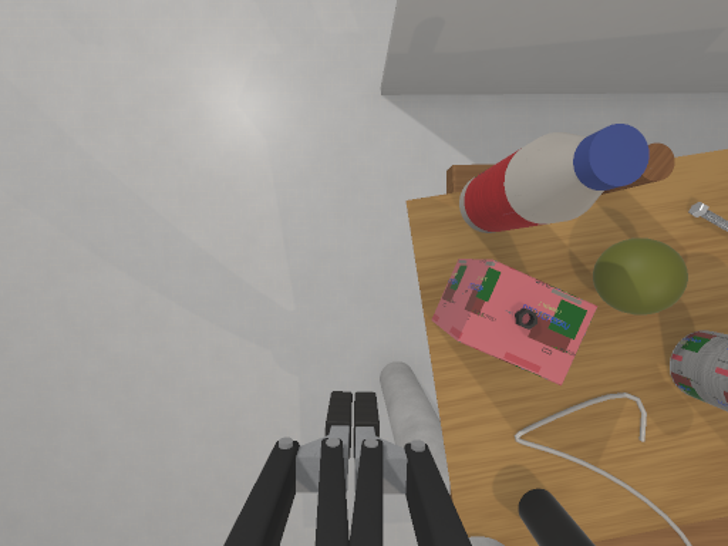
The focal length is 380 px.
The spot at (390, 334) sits 97.2 centimetres from the camera.
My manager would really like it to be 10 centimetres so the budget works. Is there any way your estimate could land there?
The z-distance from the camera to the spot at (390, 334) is 97.2 centimetres.
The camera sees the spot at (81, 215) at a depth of 92.8 centimetres.
